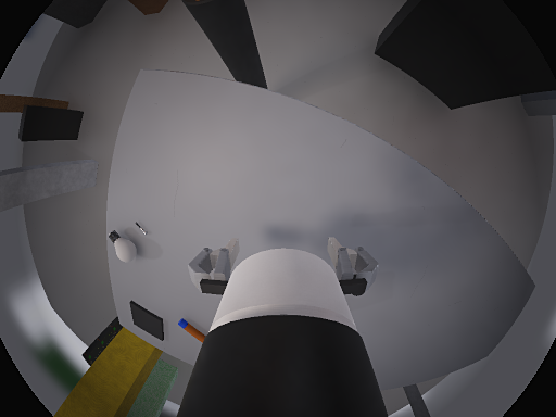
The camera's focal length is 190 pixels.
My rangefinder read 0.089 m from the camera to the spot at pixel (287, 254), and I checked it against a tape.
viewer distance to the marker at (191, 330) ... 0.259 m
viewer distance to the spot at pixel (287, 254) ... 0.089 m
